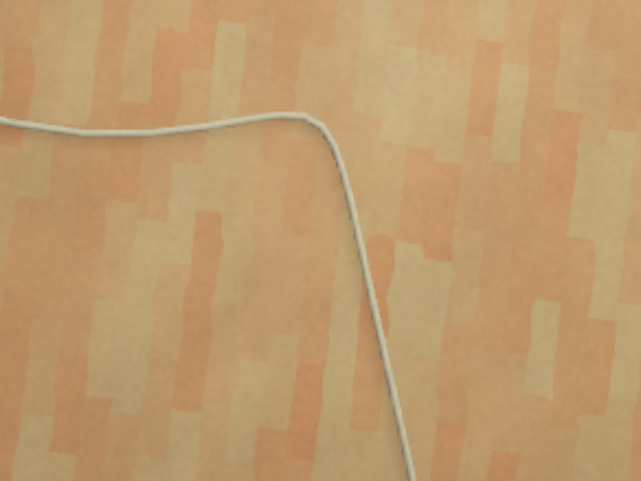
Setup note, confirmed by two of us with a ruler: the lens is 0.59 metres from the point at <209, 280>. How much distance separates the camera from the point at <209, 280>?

0.59 metres

